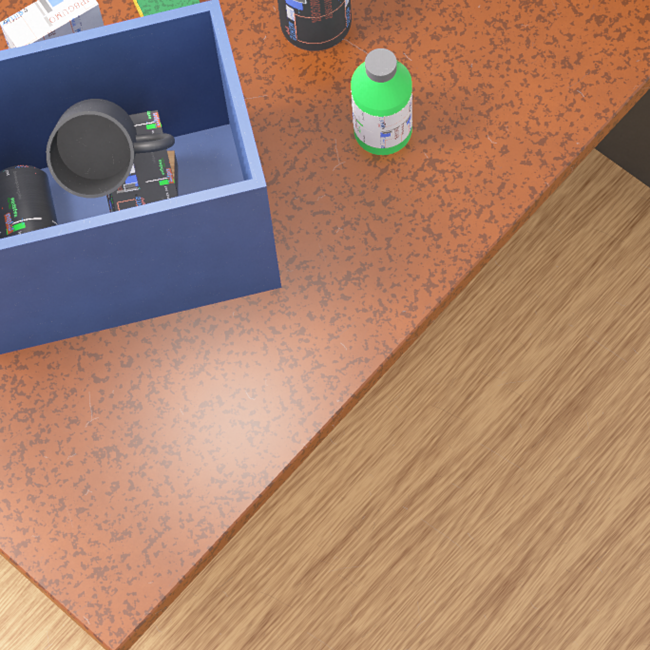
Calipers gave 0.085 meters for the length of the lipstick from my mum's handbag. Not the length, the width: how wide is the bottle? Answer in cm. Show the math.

Distance from the camera ≈ 195.3 cm
Opposite edges: (352, 101), (411, 101)
Span in the image = 411 - 352 = 59 px
Focal length ≈ 2020 px
Real span = distance from the camera · span in the image / focal length = 195.3 · 59 / 2020 = 5.7 cm
